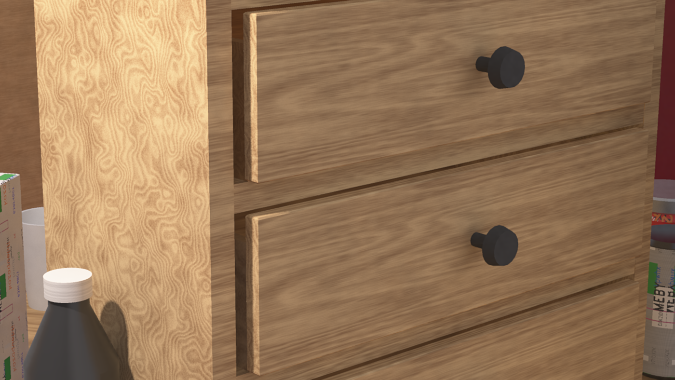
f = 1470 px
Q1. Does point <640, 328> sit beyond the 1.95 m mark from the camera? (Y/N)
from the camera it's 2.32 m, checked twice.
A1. Y

